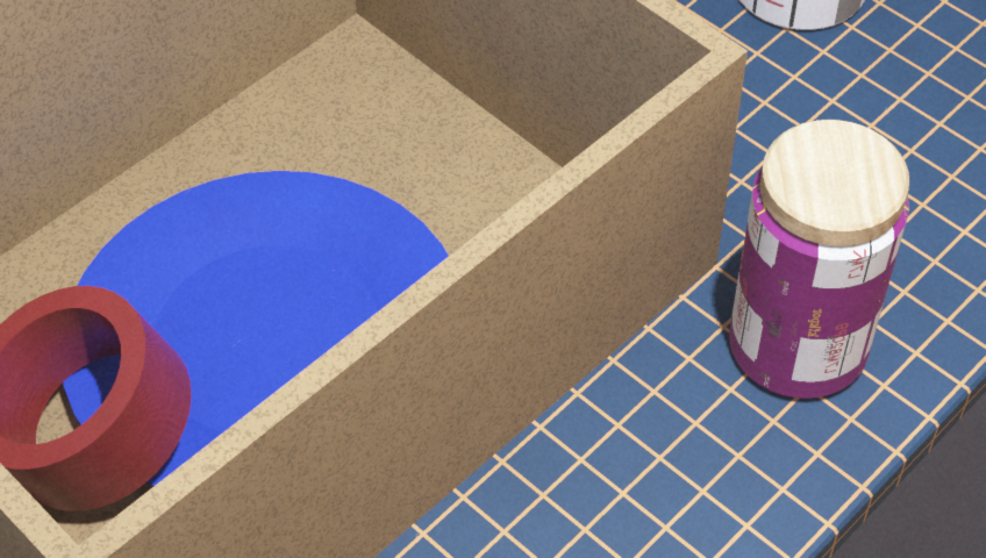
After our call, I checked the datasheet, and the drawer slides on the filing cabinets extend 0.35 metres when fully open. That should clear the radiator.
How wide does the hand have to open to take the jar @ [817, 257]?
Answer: 0.073 metres
